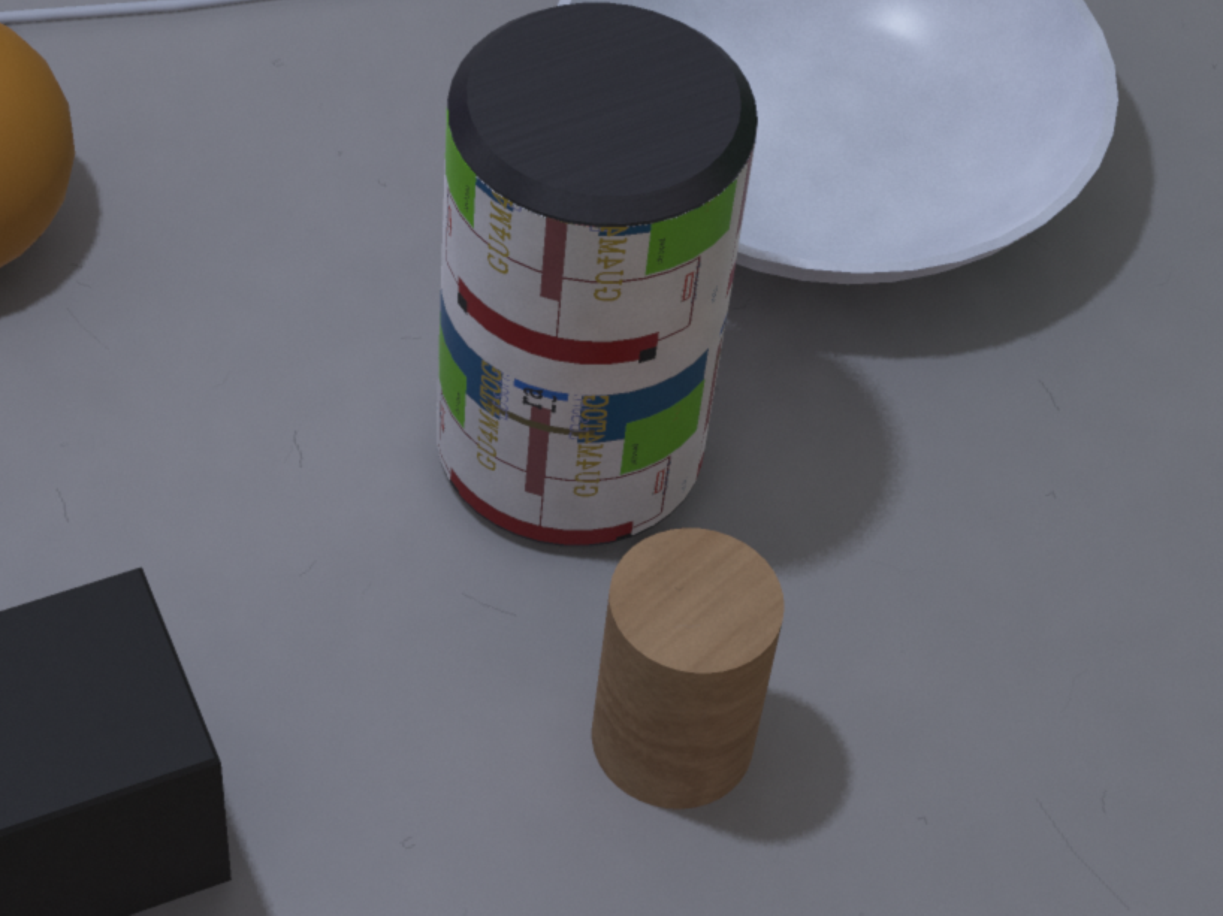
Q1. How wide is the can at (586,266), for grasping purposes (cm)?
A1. 6.4 centimeters wide.

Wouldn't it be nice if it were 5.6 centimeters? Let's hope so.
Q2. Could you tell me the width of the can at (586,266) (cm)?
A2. About 6.4 centimeters.

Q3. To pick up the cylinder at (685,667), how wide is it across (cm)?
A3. Probably around 3.5 centimeters.

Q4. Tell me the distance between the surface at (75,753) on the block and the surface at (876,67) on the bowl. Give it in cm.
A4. The distance is about 32.3 centimeters.

